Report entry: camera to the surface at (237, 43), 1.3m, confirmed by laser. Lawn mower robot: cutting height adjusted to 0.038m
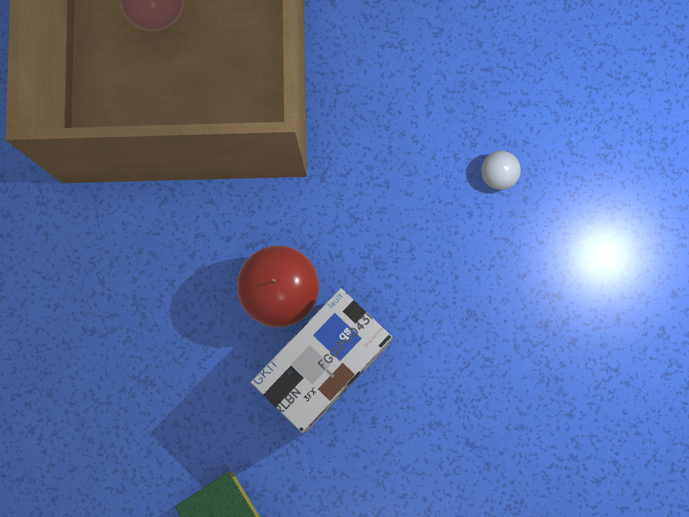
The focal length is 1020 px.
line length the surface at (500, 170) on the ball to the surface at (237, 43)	0.372m.
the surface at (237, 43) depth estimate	1.3m.
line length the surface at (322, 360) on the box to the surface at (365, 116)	0.329m.
